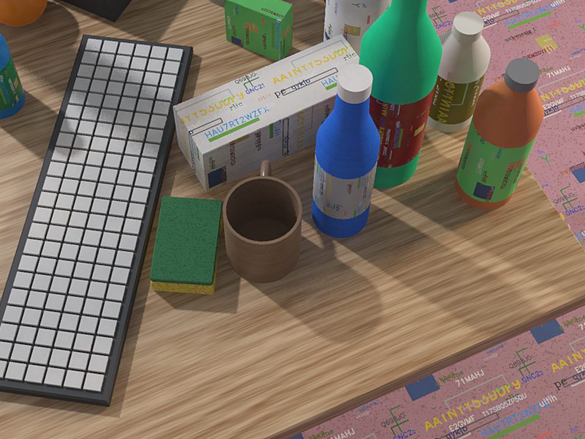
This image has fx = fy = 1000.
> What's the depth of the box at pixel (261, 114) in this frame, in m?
1.033 m
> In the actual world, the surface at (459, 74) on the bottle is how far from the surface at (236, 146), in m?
0.239 m
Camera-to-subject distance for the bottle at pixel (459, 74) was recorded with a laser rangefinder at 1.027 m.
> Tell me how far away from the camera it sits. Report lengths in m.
1.027 m
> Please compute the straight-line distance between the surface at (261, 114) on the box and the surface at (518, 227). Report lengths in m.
0.293 m
